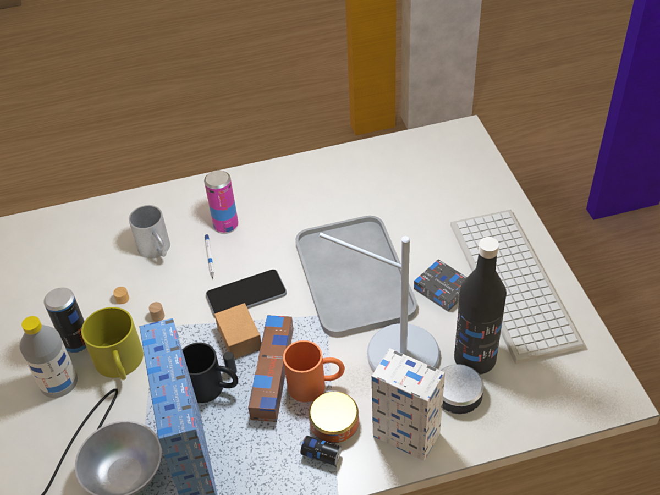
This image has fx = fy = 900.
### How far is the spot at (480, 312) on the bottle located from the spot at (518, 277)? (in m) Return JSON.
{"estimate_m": 0.28}

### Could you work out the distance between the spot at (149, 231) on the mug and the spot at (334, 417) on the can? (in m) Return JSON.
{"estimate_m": 0.55}

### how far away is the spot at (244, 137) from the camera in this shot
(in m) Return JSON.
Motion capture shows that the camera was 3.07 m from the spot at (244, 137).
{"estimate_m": 3.07}

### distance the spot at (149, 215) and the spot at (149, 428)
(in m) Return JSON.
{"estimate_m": 0.5}

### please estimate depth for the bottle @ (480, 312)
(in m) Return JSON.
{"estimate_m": 1.47}

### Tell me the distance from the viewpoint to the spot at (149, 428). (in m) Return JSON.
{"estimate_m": 1.5}

